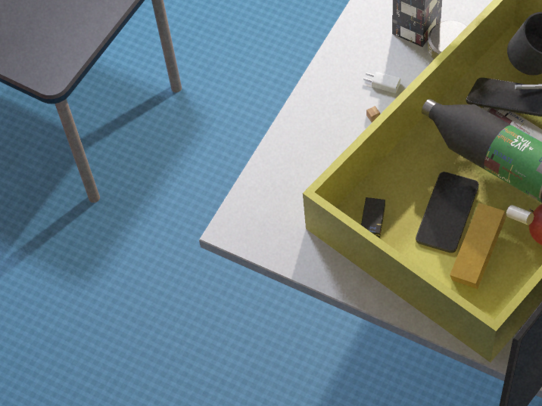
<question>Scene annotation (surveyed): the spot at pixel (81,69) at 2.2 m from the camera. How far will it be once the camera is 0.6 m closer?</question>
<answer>1.6 m</answer>
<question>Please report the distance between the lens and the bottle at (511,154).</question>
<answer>1.64 m</answer>
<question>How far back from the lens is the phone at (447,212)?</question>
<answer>1.72 m</answer>
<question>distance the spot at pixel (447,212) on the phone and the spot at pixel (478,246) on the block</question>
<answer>0.08 m</answer>
